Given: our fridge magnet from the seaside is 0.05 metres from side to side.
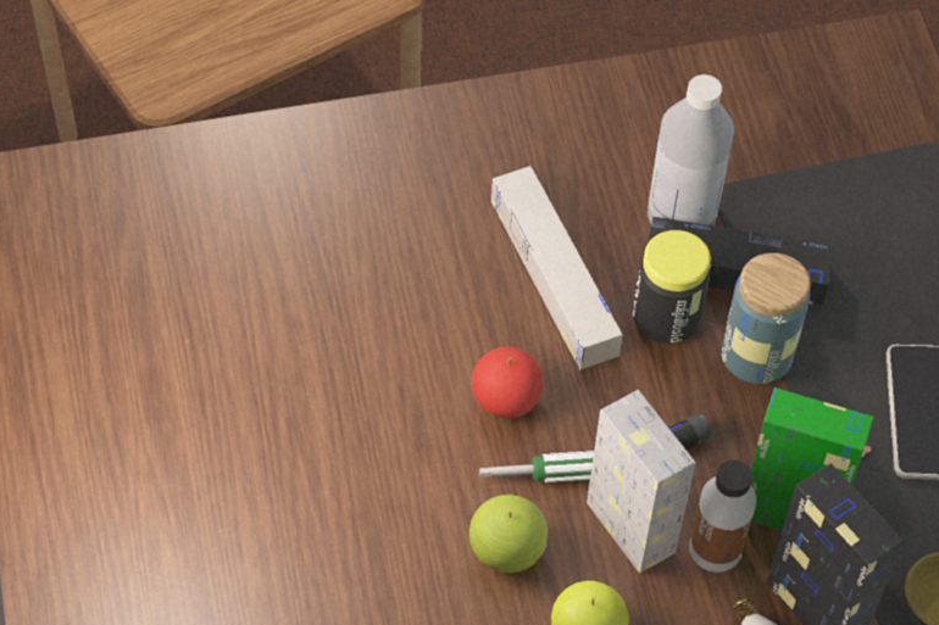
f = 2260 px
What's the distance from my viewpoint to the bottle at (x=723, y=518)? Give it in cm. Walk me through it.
Real span ≈ 4.7 cm
Edges: (697, 509), (750, 522)
Span in the image = √((750 − 697)² + (522 − 509)²) = 55 px
Distance from the camera = focal length × real span / span in the image = 2260 × 4.7 / 55 = 193.1 cm
